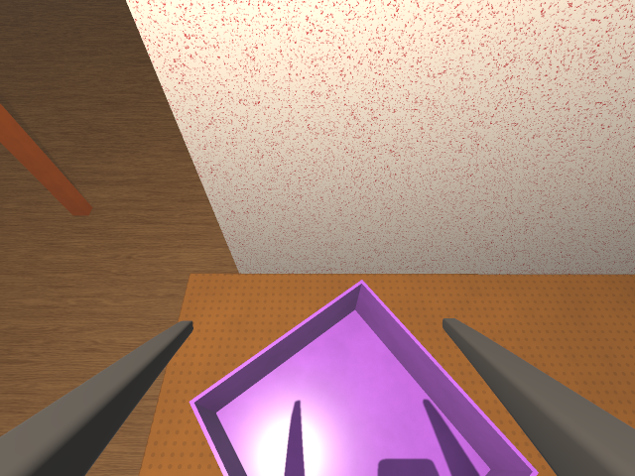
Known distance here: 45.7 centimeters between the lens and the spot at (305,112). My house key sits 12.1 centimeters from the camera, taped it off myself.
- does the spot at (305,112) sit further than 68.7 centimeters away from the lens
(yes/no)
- no
